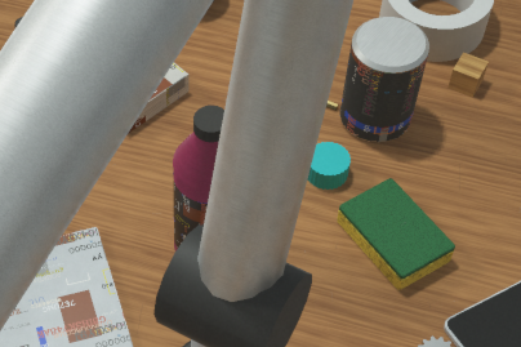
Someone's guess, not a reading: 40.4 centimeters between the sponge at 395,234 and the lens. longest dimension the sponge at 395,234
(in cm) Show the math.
Distance: about 109.7 cm
Edge pixels: (360, 193), (430, 271)
Size in the image = sqrt((430 - 360)^2 + (271 - 193)^2) = 105 px
Focal length: about 1150 px
Actual size = distance * size in the image / focal length = 109.7 * 105 / 1150 = 10.0 cm
